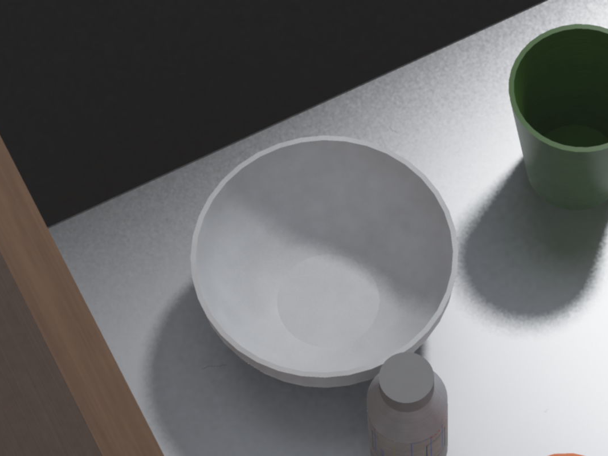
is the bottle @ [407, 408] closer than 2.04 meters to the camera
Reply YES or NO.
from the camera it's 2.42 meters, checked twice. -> NO.
